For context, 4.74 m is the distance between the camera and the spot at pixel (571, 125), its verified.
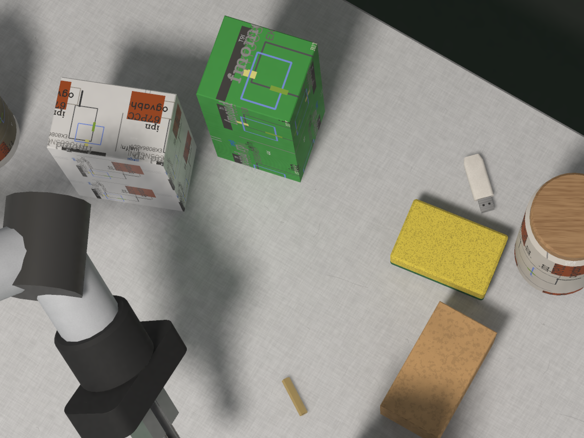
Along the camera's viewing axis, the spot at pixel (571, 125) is 4.74 m out.
